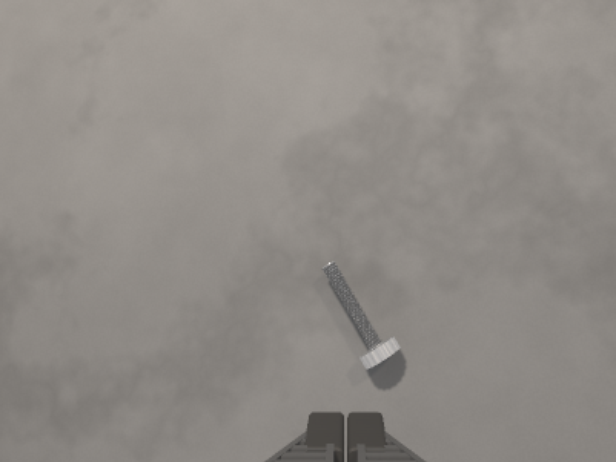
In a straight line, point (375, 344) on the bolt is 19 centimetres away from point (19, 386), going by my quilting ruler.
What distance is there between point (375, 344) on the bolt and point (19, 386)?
19 centimetres
